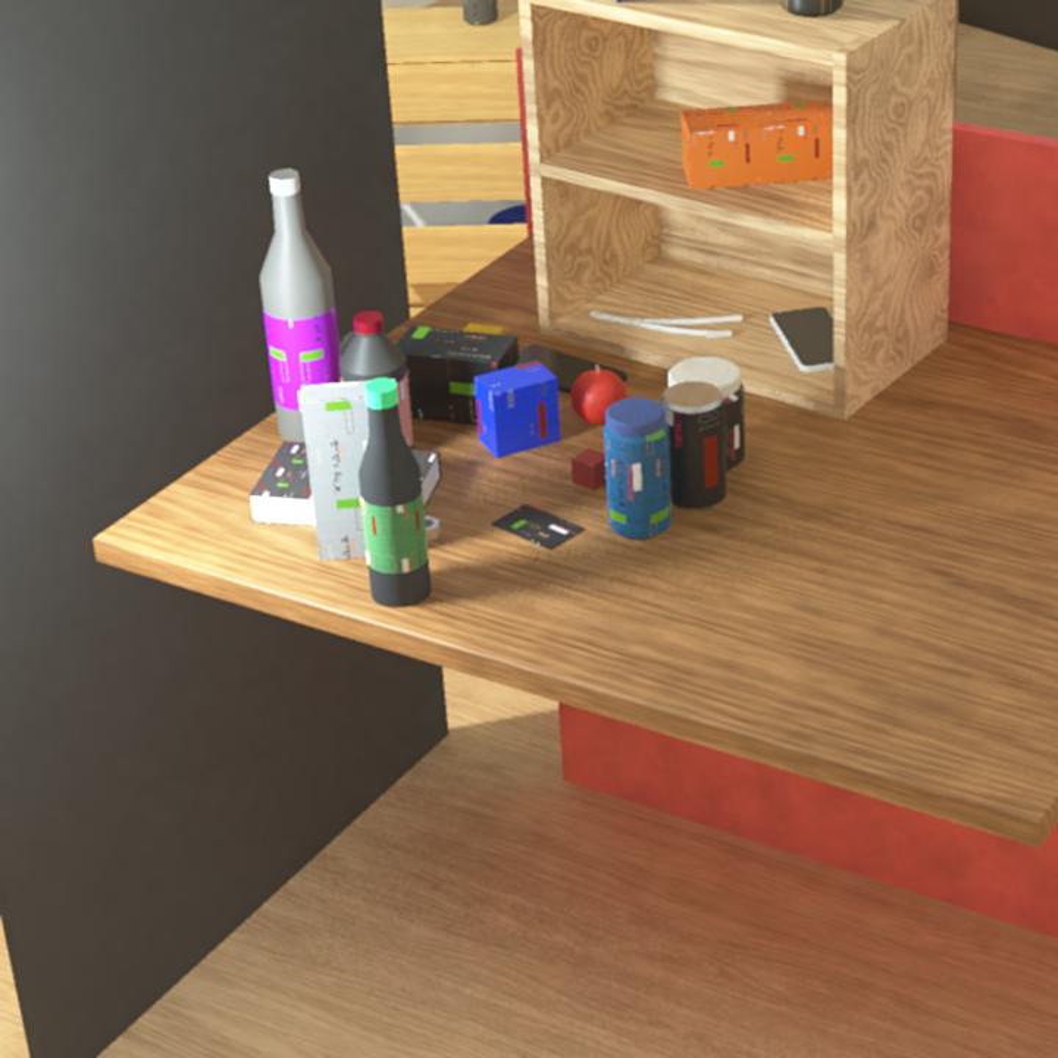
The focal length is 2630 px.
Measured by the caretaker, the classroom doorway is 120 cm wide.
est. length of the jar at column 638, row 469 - 14 cm
